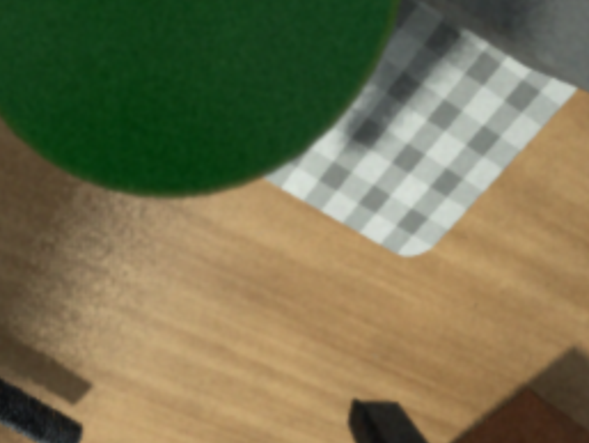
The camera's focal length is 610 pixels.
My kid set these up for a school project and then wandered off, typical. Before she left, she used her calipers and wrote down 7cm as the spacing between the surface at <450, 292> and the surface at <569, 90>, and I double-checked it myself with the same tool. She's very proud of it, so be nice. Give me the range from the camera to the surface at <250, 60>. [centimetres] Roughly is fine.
7cm
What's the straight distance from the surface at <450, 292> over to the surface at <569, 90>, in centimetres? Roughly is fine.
7cm
